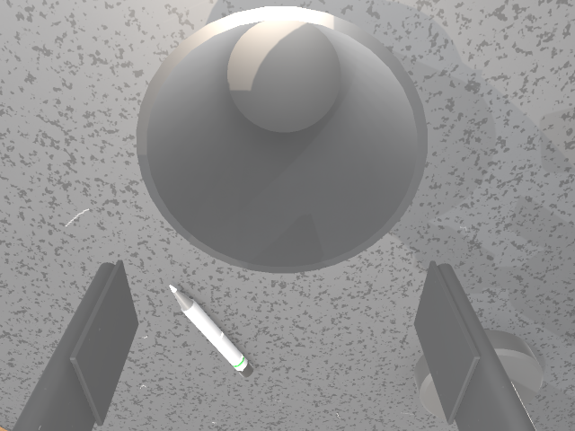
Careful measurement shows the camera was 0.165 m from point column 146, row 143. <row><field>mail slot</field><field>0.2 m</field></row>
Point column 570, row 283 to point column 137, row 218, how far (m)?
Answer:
0.377 m
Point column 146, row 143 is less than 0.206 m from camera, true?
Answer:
yes
